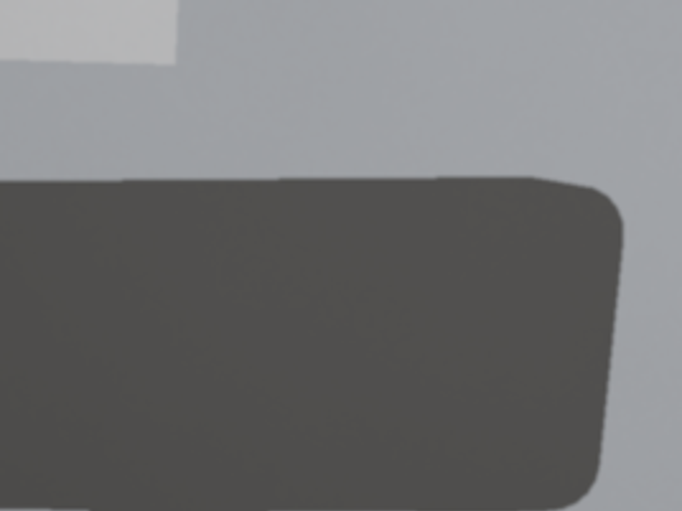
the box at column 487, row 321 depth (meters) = 0.071
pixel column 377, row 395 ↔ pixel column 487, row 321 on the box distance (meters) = 0.012
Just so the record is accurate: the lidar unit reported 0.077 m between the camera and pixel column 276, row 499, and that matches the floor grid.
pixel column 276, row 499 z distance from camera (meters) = 0.077
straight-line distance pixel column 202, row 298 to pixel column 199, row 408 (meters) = 0.01
